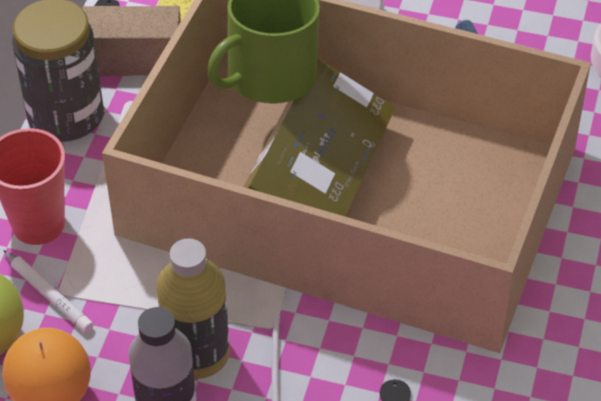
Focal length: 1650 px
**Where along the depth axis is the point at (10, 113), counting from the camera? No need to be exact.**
~2.9 meters

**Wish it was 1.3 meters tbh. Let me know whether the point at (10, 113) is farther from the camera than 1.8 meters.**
yes

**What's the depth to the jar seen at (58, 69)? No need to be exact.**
~1.6 meters

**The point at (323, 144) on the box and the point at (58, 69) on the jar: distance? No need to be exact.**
~0.3 meters

